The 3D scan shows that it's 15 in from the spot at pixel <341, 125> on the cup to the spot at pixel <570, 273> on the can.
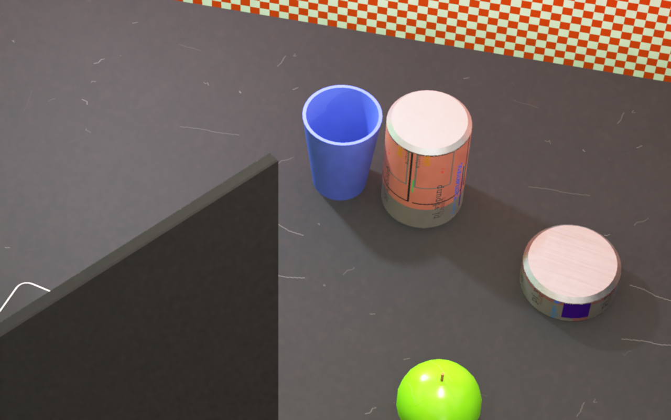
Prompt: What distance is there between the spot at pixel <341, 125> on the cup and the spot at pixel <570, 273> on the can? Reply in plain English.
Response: I get 15 in.

